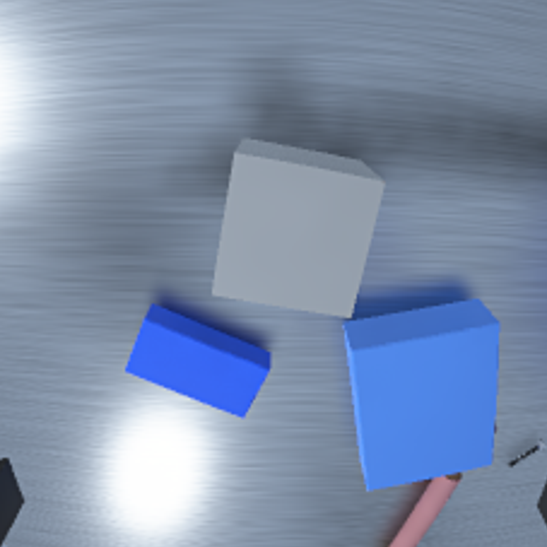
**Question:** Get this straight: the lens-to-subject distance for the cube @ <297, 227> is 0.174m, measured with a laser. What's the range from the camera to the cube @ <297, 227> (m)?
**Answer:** Depth: 0.174m.

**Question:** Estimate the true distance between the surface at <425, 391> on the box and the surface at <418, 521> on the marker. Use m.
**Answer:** I get 0.11m.

